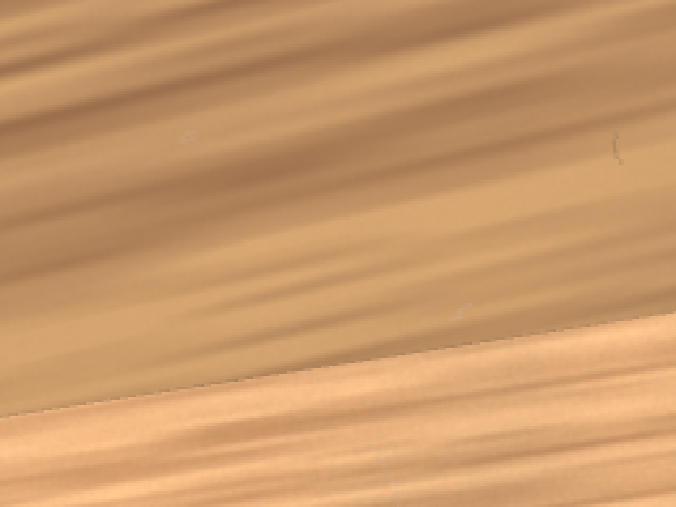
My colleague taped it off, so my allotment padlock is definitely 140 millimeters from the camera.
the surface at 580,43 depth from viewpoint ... 139 millimeters
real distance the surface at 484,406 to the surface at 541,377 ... 8 millimeters
